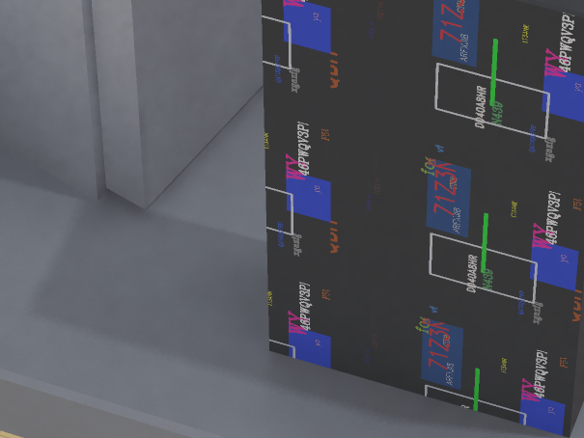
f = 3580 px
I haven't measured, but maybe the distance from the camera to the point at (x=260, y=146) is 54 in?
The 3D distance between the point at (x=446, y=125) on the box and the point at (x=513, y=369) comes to 4 in.
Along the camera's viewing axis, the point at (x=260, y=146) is 41 in out.
